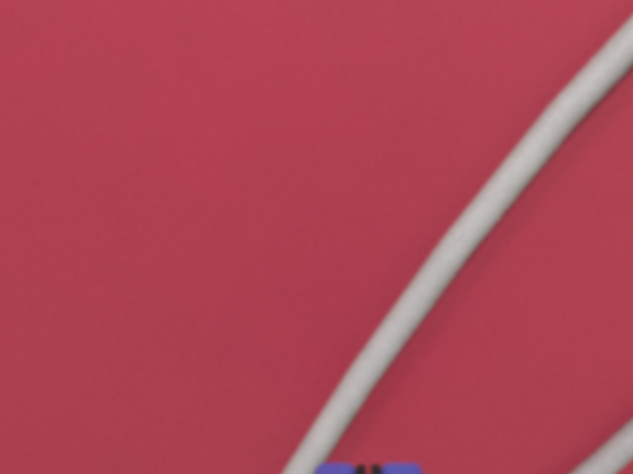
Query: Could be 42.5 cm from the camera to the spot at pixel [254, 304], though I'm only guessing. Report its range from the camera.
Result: Approximately 15.4 cm.
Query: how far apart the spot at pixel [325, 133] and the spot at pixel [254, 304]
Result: Approximately 3.4 cm.
